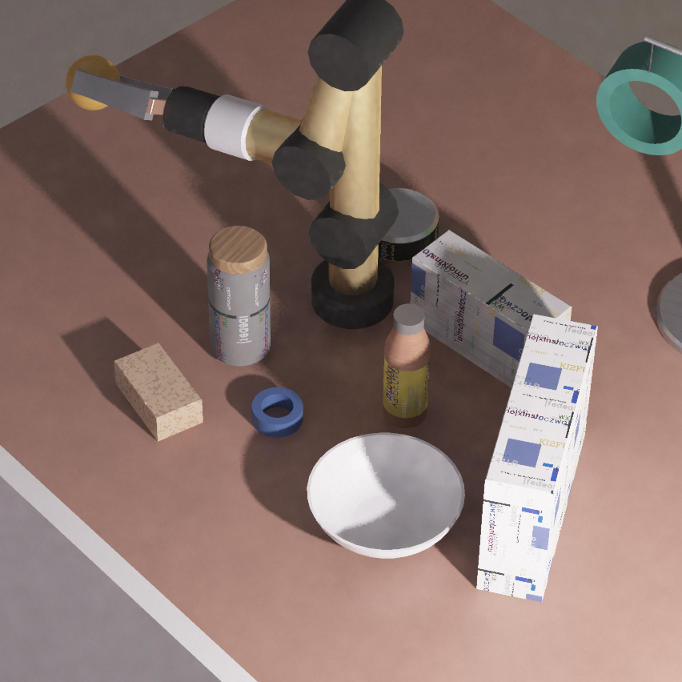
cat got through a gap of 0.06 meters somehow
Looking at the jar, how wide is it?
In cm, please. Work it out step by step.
Distance from the camera ≈ 254.9 cm
Edges: (208, 296), (269, 295)
Span in the image = √((269 - 208)² + (296 - 295)²) = 61 px
Focal length ≈ 2570 px
Actual span = distance from the camera · span in the image / focal length = 254.9 · 61 / 2570 = 6.1 cm
